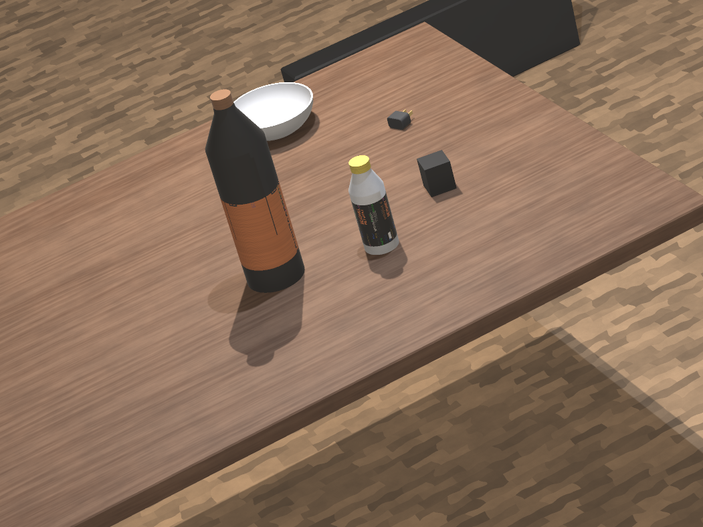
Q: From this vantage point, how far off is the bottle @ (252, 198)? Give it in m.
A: approximately 3.01 m
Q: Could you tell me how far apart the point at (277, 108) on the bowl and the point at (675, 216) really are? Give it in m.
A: approximately 0.81 m
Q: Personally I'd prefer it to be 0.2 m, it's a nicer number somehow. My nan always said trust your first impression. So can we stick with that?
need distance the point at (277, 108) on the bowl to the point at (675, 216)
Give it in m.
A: approximately 0.81 m
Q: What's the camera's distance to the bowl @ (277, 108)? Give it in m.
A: approximately 3.54 m
